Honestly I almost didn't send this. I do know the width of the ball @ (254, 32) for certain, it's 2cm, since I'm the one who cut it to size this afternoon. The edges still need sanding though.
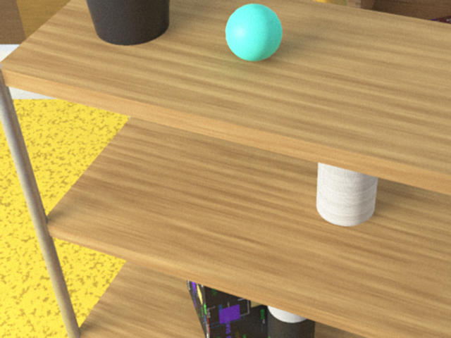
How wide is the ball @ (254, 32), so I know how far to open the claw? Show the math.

Real span = 2.0 cm (given)
So the width is 2.0 cm.
